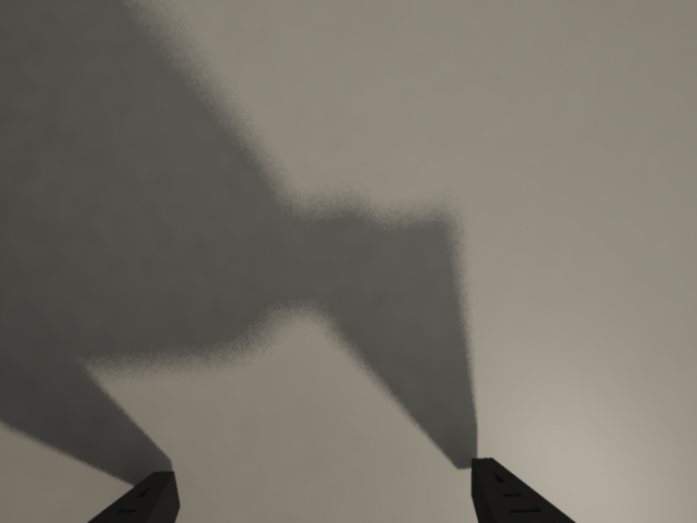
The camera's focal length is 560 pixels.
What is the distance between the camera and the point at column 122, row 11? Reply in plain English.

98 millimetres.

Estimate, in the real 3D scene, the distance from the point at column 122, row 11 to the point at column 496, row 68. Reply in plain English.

That's roughly 68 millimetres.

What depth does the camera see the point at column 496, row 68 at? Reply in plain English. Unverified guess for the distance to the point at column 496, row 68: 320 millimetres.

103 millimetres or so.

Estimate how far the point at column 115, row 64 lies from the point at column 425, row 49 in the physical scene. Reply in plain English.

The distance is about 56 millimetres.

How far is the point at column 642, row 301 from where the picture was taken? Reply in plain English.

Approximately 119 millimetres.

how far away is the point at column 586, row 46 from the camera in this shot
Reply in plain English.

It's 103 millimetres away.

